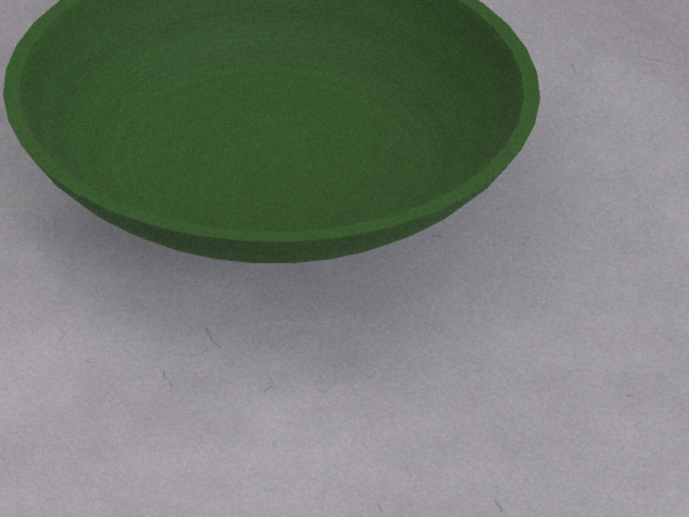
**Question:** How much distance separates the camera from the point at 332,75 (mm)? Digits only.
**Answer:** 692

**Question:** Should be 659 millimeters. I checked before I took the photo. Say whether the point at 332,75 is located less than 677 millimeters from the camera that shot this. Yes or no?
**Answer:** yes

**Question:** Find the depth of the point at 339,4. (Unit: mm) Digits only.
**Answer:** 664

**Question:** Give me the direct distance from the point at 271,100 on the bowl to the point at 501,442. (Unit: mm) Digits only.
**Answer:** 101

